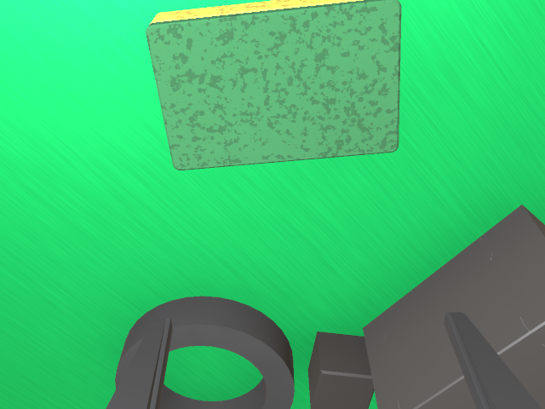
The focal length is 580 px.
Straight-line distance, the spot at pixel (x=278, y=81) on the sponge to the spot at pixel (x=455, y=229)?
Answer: About 0.137 m, straight-line.
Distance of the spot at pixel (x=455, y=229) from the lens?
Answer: Close to 0.322 m.
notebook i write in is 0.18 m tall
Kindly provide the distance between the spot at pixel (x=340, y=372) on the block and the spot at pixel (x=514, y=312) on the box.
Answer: I get 0.106 m.
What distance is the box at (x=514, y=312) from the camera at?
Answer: 0.274 m from the camera.
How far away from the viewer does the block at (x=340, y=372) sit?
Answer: Approximately 0.334 m.
